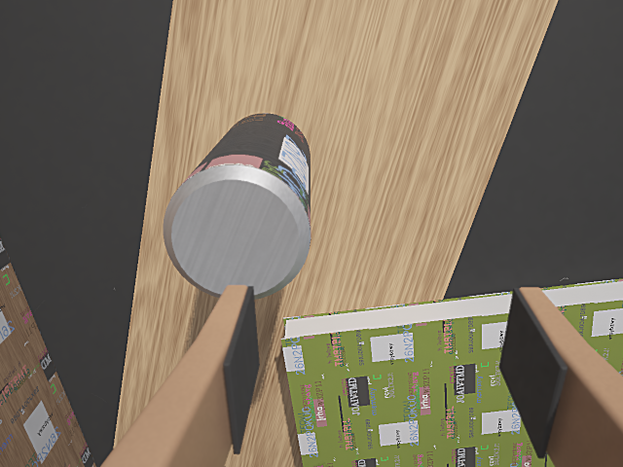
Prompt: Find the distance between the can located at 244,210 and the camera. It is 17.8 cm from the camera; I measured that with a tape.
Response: 17.8 cm

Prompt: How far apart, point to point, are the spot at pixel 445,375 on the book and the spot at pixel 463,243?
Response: 9.2 cm

